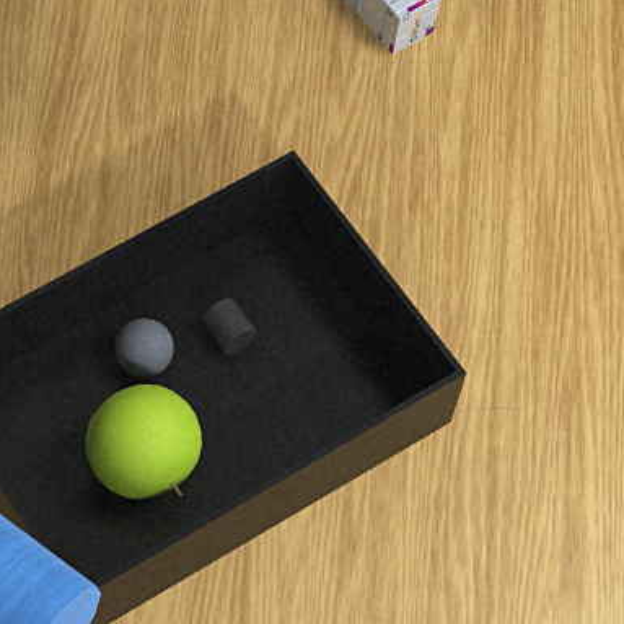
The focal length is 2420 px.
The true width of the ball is 0.04 metres.
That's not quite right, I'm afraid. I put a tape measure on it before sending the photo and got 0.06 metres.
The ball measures 0.06 metres across.
